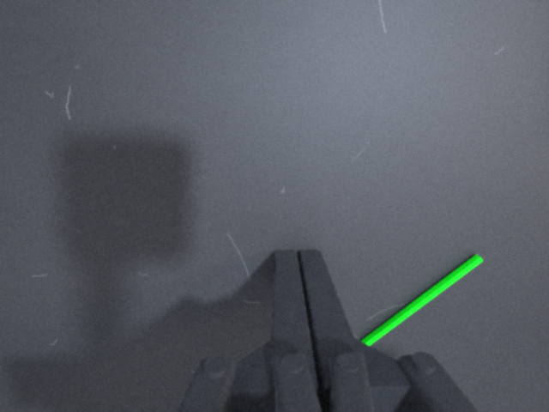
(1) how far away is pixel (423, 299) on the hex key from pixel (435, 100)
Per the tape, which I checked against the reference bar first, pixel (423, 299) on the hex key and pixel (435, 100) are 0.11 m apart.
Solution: Straight line: 0.11 m.
